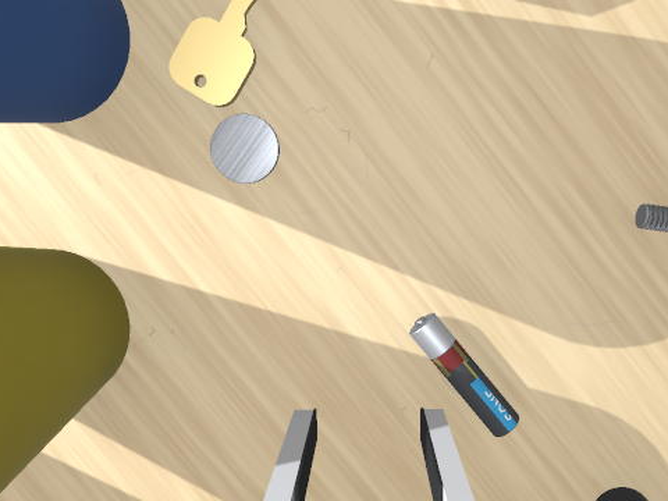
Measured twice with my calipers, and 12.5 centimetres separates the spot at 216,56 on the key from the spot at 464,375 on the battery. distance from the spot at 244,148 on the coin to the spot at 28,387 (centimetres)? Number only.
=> 8.9
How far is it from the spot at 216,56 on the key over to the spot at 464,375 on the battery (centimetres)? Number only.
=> 12.5
